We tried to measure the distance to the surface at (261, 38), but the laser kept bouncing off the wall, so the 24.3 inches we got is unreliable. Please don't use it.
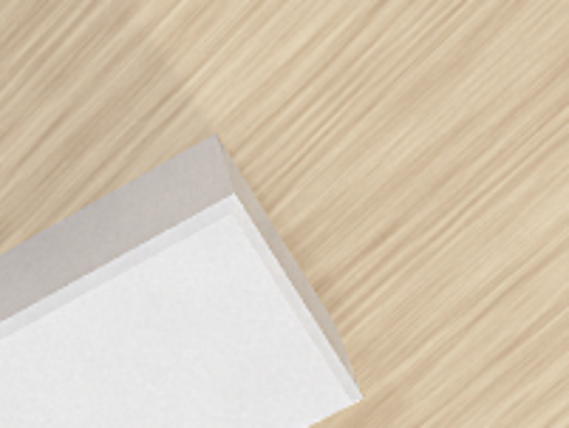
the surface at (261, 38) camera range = 8 inches.
